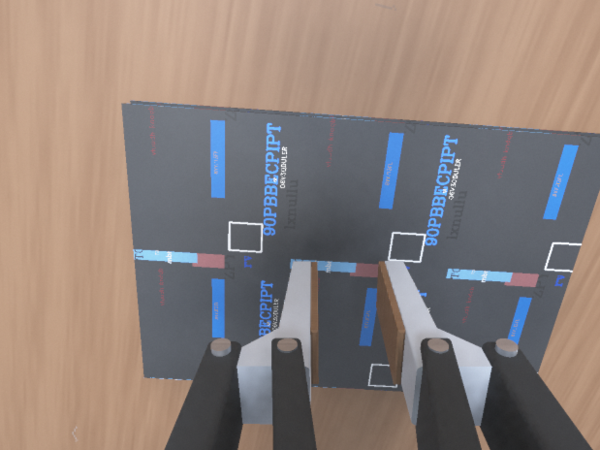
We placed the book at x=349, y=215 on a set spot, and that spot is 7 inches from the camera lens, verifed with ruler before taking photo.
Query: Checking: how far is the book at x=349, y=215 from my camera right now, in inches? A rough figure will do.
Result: 7
